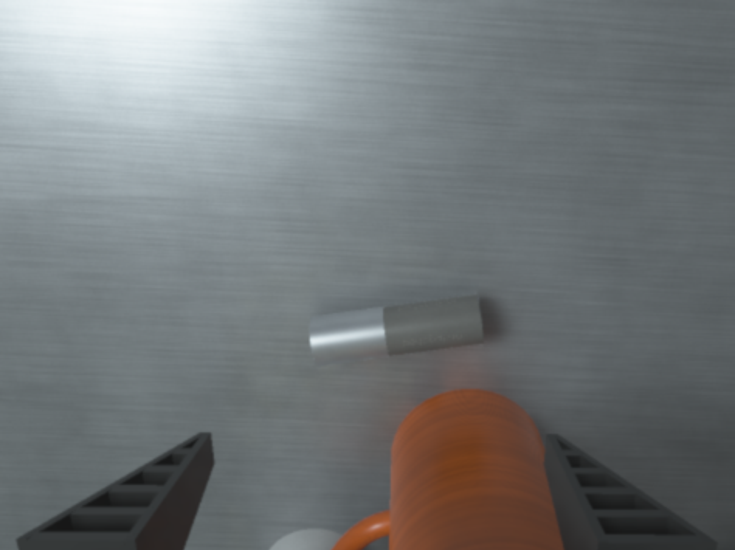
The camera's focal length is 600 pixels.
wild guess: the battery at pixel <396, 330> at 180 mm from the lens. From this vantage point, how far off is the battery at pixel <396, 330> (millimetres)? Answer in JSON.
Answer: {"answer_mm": 242}
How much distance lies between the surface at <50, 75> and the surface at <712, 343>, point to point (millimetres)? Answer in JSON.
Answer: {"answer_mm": 296}
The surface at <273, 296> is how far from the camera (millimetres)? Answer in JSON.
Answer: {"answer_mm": 261}
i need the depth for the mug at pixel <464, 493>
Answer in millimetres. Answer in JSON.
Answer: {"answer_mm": 211}
